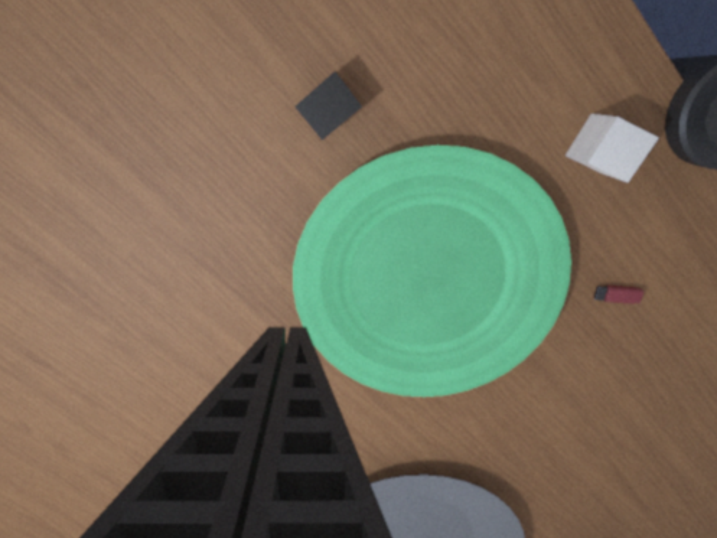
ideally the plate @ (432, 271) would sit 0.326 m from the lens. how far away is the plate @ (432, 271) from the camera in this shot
0.404 m
